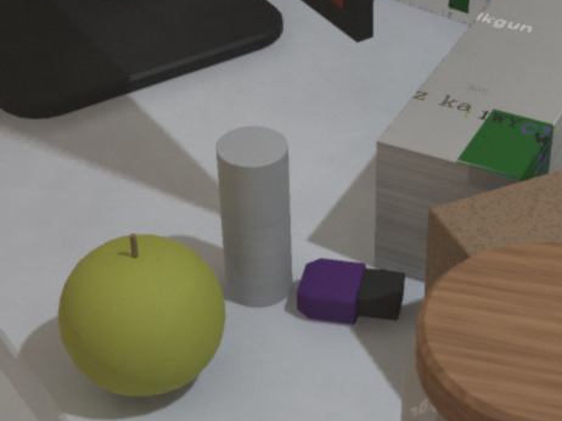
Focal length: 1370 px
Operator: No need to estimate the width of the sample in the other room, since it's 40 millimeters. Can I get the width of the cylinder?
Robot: Approximately 28 millimeters
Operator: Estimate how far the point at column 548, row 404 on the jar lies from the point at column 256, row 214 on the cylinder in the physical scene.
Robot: Approximately 243 millimeters
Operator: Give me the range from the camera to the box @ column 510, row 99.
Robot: Approximately 598 millimeters
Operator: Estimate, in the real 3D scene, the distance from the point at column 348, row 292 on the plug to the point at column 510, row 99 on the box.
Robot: Approximately 111 millimeters
